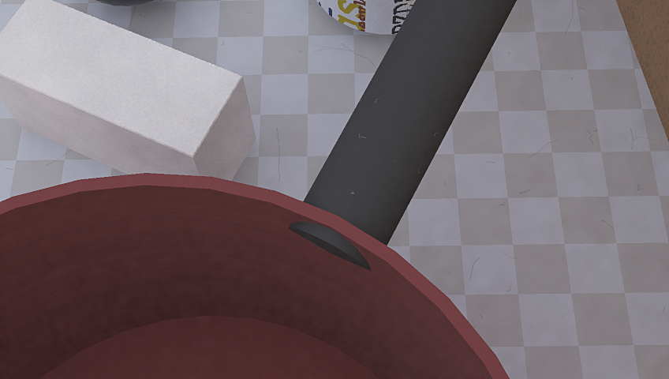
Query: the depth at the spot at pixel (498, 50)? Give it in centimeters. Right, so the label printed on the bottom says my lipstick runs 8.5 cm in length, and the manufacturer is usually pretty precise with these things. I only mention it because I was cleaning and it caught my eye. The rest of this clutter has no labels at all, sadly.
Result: approximately 30.8 cm
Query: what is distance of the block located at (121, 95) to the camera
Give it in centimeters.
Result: approximately 25.4 cm
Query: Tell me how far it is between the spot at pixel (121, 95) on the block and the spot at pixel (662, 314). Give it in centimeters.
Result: approximately 18.6 cm
